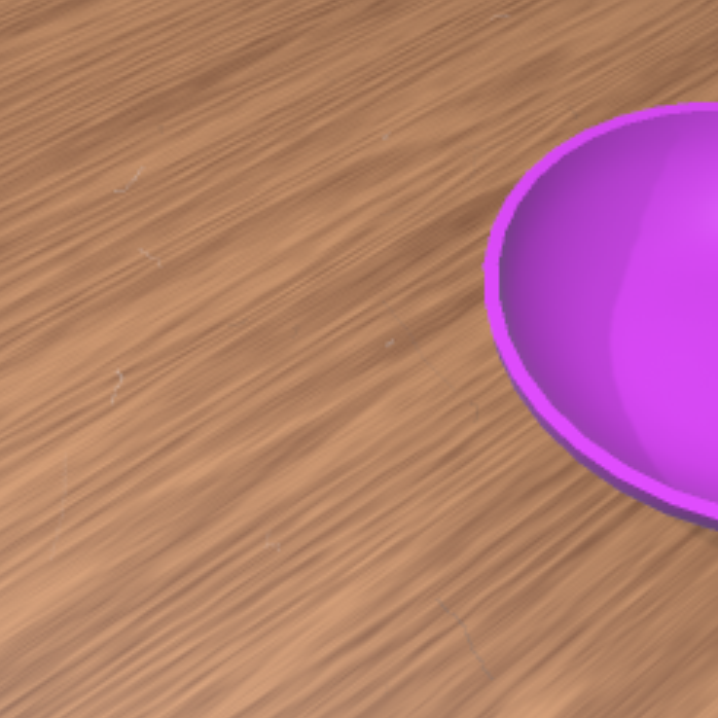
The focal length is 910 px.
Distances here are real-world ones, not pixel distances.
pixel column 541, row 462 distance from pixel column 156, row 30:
187 mm
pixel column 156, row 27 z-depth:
290 mm
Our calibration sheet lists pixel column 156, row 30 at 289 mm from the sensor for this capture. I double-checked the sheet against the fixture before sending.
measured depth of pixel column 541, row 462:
192 mm
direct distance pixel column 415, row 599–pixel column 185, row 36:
194 mm
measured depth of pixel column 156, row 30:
289 mm
